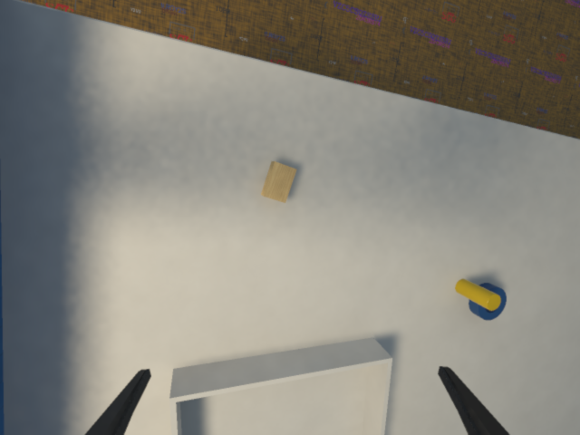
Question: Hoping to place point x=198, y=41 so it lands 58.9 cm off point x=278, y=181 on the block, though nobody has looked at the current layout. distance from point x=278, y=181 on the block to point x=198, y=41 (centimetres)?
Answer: 97cm or so.

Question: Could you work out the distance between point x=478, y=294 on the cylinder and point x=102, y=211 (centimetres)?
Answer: Looks like 51.9cm.

